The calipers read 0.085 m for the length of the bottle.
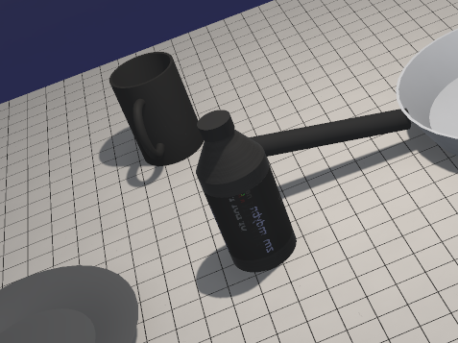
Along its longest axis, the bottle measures 0.085 m.
